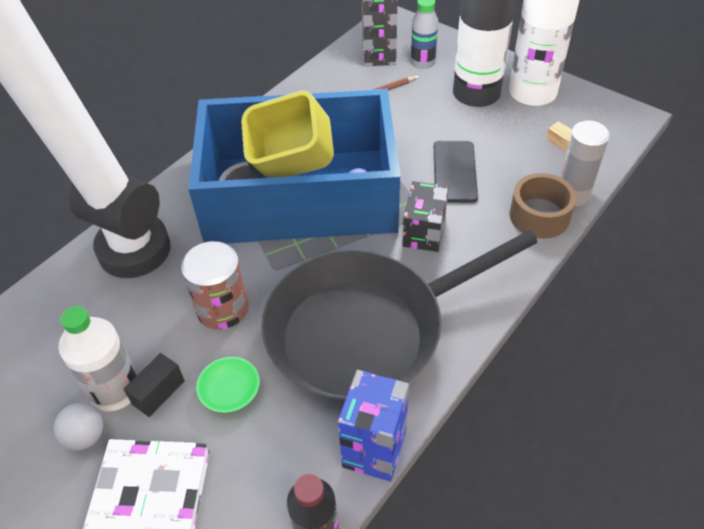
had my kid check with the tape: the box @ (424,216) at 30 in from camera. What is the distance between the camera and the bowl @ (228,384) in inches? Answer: about 27.3 in
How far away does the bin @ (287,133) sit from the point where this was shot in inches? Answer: about 31.2 in
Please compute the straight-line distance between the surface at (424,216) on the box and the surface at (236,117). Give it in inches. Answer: about 10 in
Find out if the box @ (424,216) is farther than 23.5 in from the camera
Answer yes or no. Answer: yes
